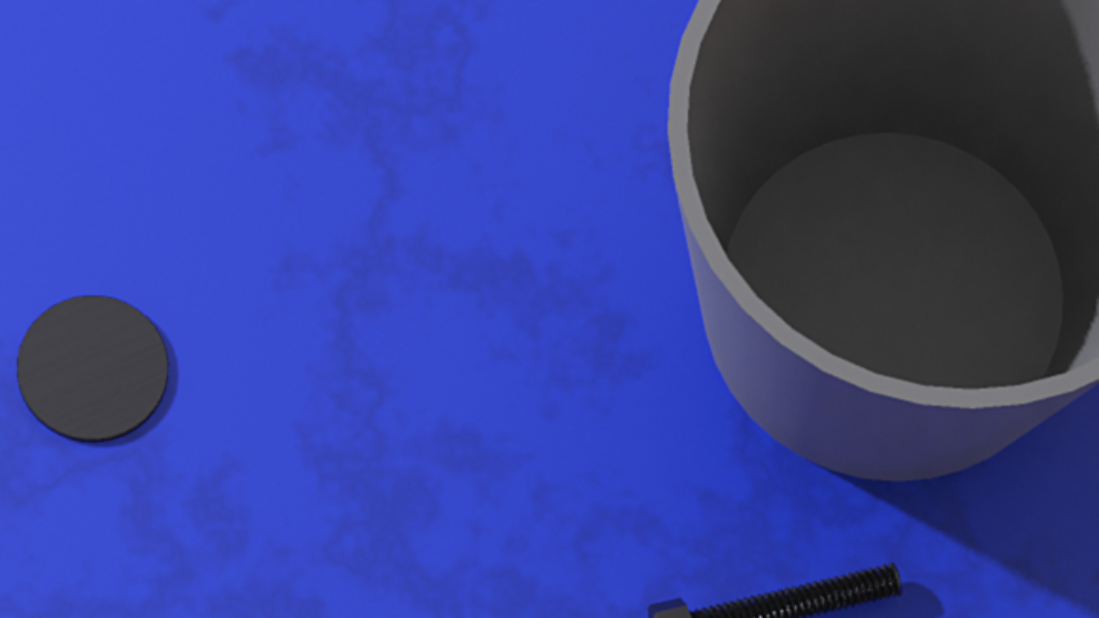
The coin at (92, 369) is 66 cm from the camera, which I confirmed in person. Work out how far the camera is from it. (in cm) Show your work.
Distance ≈ 66.0 cm (from the question)
So the depth is 66.0 cm.
